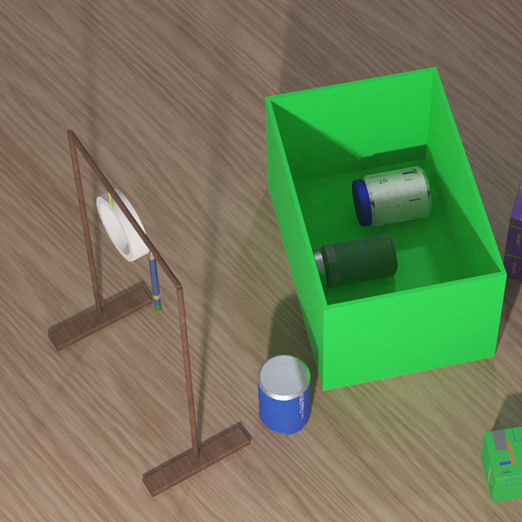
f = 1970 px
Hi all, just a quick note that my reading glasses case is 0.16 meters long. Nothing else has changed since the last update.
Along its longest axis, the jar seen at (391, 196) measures 0.1 meters.
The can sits 2.7 meters from the camera.
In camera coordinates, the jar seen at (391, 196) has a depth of 3 meters.
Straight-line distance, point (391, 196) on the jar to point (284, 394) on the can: 0.4 meters.
